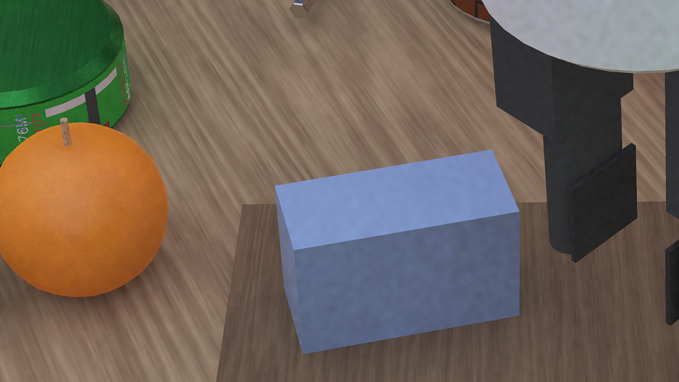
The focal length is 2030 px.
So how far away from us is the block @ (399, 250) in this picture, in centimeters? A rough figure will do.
65

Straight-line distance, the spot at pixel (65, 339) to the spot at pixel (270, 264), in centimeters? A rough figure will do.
8

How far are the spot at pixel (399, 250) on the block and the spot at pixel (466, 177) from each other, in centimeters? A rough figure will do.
4

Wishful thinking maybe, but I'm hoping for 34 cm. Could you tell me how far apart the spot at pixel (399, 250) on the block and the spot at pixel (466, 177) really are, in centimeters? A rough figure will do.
4

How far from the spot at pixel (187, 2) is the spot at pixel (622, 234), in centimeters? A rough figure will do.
23

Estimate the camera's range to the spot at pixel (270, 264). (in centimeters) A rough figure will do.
71

